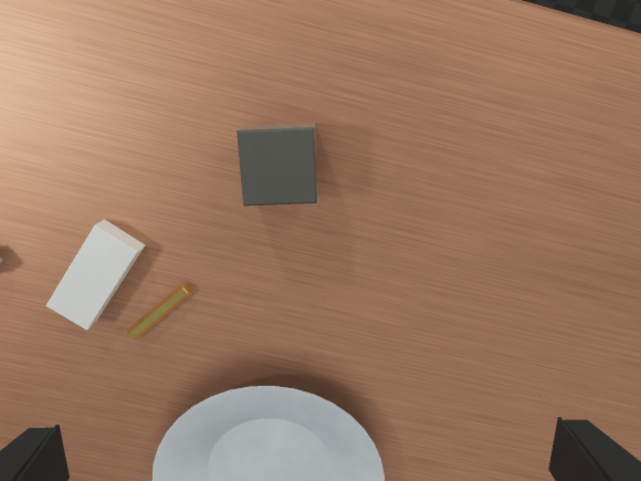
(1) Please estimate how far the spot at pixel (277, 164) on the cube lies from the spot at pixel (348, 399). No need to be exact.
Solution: They're about 17 centimeters apart.
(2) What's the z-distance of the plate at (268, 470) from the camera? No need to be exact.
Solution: The camera is 34 centimeters from the plate at (268, 470).
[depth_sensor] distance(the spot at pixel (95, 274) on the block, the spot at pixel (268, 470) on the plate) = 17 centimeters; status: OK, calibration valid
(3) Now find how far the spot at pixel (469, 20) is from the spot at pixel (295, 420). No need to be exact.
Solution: Straight line: 25 centimeters.
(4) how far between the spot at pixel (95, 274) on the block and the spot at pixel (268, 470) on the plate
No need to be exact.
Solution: No need to estimate: it's 17 centimeters.
